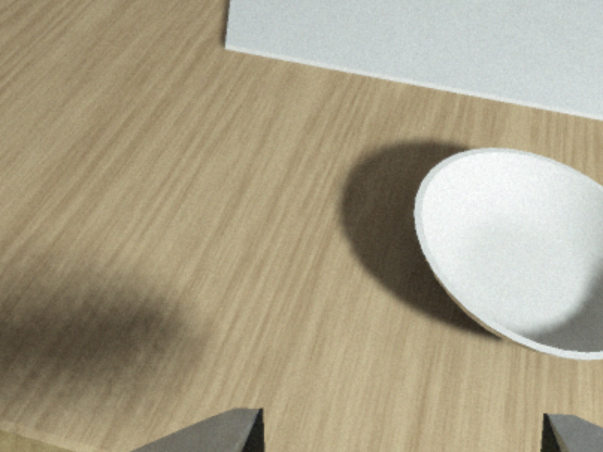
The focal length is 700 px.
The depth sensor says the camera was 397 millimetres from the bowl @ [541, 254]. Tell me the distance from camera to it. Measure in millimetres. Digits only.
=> 397
